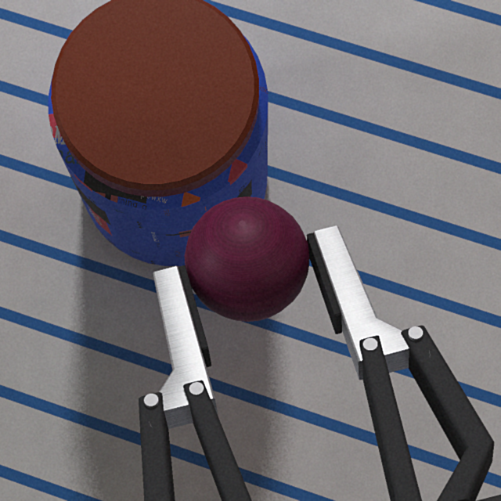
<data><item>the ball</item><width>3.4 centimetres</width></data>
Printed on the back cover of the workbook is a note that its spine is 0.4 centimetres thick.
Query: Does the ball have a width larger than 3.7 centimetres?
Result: no
